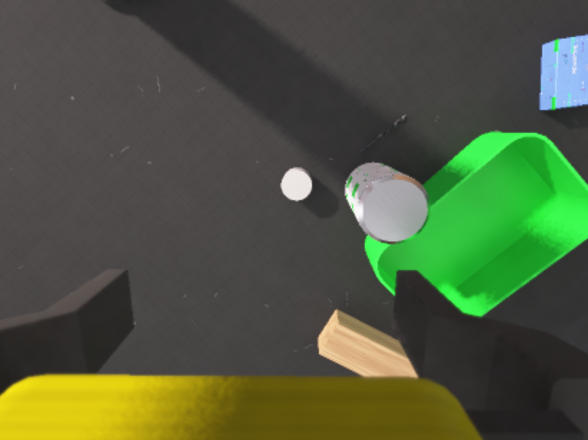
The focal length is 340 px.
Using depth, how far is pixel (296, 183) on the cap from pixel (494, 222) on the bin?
25.2 centimeters
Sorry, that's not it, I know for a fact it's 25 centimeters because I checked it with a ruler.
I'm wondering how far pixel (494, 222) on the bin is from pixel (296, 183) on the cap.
25 centimeters
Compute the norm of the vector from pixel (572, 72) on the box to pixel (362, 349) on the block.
38.9 centimeters
